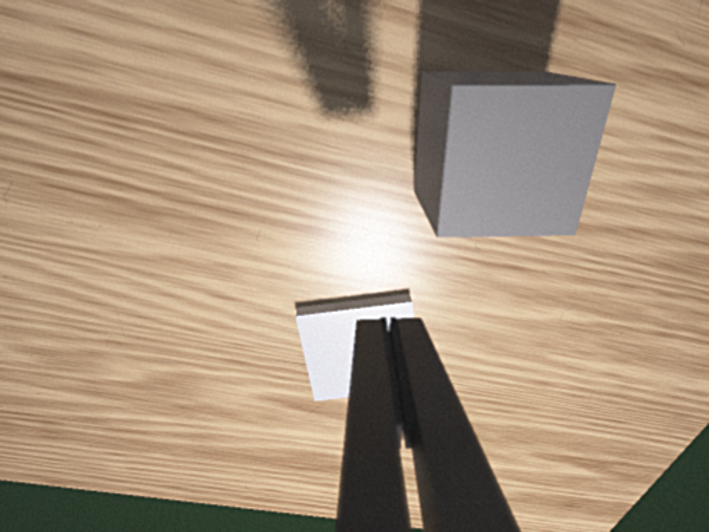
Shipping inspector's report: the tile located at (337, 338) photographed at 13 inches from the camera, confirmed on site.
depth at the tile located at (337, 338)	13 inches
